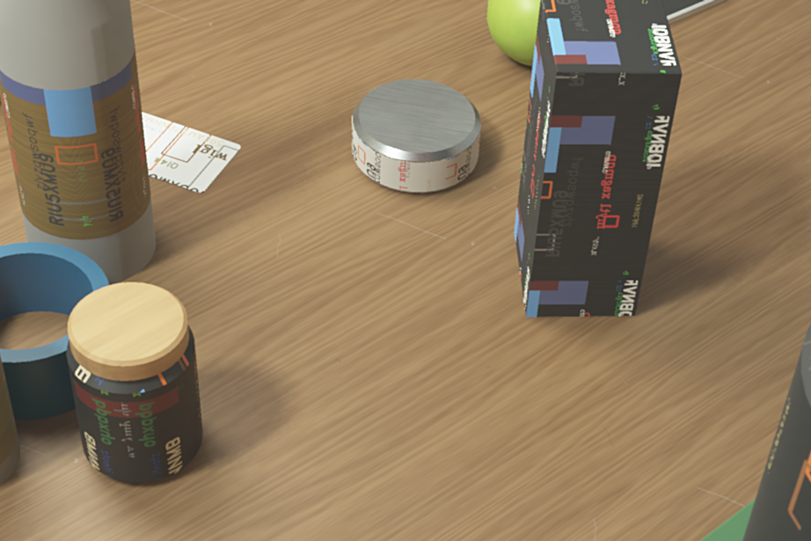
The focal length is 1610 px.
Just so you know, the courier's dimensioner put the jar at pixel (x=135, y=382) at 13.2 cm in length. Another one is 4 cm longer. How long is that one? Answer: 17.2 cm
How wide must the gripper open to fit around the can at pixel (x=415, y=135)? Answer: 10.1 cm
